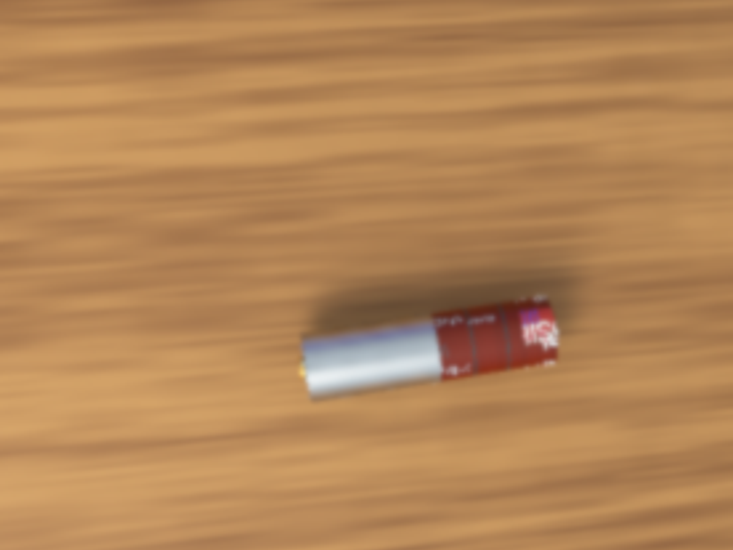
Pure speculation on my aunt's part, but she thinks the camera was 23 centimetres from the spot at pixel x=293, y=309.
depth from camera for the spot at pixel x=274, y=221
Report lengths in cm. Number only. 32.7
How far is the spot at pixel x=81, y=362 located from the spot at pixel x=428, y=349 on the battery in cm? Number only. 8.9
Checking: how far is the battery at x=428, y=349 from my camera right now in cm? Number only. 31
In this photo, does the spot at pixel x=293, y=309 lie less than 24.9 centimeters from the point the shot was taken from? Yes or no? No.
